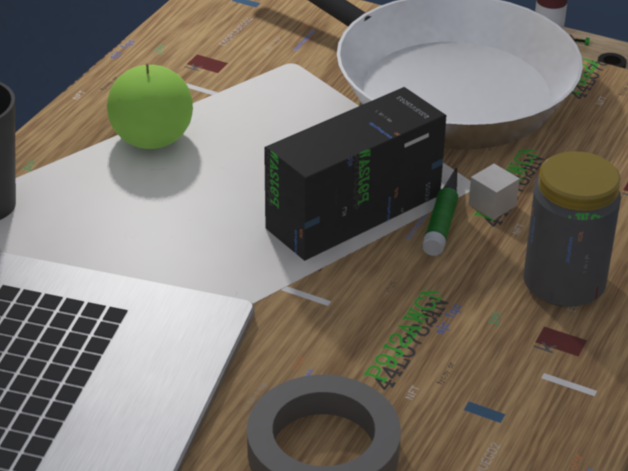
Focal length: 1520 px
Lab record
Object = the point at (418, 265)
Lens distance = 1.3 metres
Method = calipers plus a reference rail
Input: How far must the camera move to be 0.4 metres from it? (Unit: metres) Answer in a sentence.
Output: That comes to 0.9 metres.
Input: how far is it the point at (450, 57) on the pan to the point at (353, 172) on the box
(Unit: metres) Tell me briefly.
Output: 0.32 metres
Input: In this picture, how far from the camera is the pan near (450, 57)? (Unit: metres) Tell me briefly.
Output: 1.55 metres.
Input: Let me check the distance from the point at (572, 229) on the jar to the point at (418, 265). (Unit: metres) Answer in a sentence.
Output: It comes to 0.15 metres.
